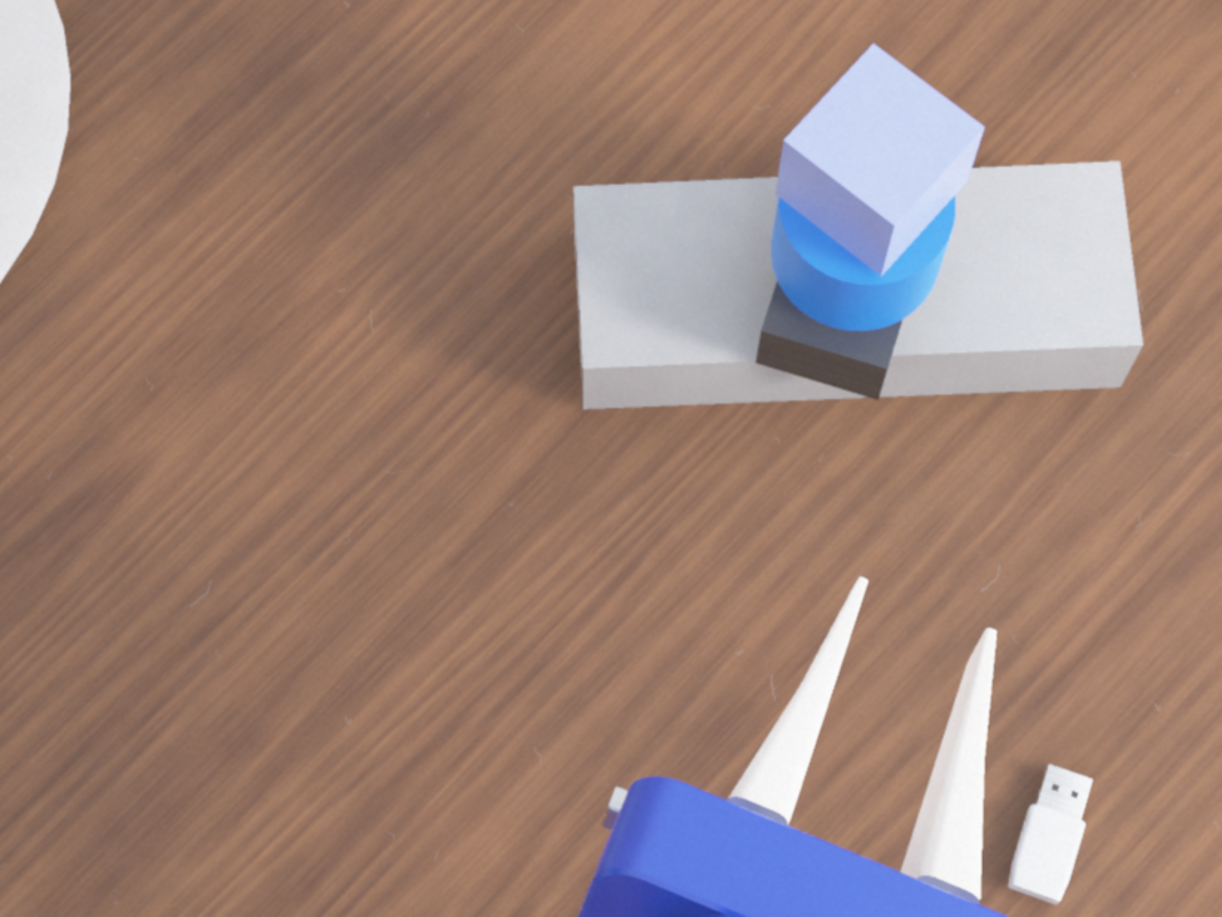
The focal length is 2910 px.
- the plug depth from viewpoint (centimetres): 77
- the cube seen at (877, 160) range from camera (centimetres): 71
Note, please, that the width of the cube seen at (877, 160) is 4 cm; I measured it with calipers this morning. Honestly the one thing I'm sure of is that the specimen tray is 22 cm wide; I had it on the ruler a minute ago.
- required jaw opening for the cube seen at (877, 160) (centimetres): 4
